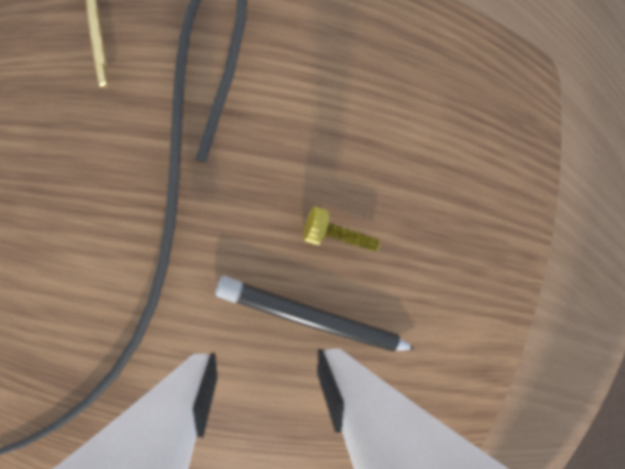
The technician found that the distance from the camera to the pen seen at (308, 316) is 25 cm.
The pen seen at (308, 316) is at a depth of 25 cm.
